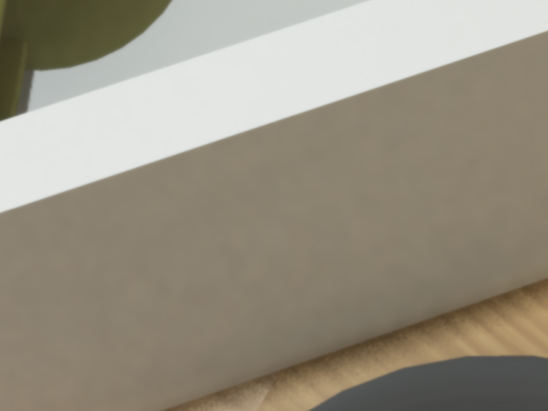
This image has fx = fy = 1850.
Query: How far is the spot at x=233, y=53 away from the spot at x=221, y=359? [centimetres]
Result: 17.2 centimetres or so.
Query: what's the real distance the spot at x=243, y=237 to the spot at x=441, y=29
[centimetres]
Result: About 6.3 centimetres.
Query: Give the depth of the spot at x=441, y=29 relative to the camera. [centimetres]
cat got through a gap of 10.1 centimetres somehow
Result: Somewhere near 21.8 centimetres.
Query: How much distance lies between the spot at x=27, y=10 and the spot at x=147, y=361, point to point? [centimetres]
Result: It comes to 9.2 centimetres.
